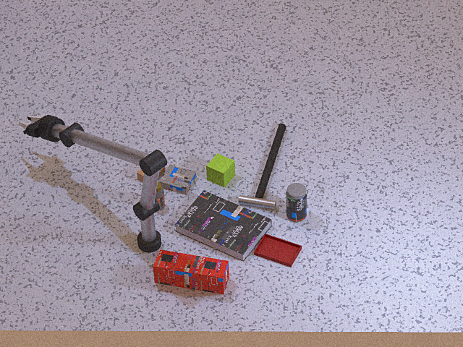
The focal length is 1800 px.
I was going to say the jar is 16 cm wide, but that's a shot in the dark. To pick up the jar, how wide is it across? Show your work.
Distance from the camera ≈ 524.5 cm
Opposite edges: (286, 202), (306, 202)
Apparent span = 306 − 286 = 20 px
Real span = distance from the camera × apparent span ÷ focal length = 524.5 × 20 ÷ 1800 = 5.8 cm
